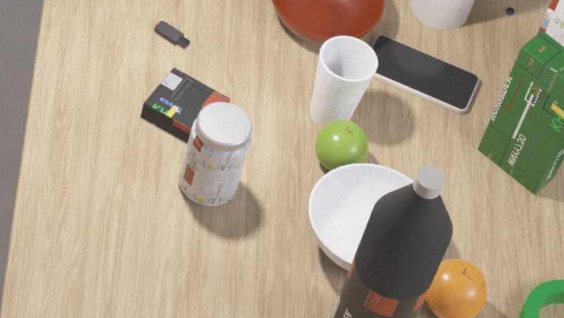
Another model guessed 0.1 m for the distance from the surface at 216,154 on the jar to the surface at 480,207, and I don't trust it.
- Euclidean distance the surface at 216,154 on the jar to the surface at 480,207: 0.36 m.
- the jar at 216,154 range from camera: 2.47 m.
